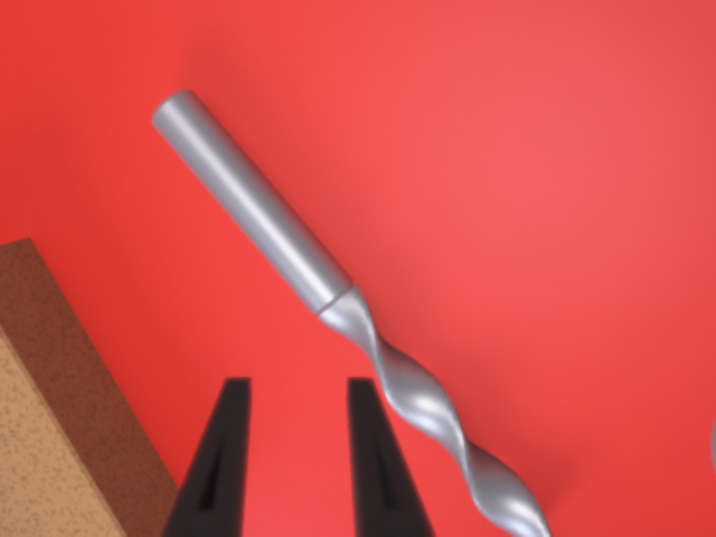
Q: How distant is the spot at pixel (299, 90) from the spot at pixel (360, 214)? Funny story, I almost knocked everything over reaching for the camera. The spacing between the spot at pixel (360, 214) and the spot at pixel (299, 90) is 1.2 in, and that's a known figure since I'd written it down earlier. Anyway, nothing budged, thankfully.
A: 1.2 in
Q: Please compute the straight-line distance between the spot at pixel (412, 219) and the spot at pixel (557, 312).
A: 1.5 in
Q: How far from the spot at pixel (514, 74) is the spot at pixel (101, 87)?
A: 3.7 in
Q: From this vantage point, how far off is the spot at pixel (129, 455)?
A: 6.7 in
